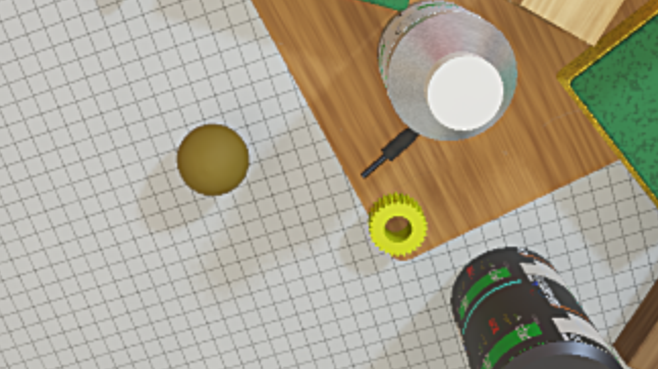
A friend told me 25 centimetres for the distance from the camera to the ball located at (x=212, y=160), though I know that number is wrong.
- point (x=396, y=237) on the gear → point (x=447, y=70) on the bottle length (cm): 15.8
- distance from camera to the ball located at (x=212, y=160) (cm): 41.8
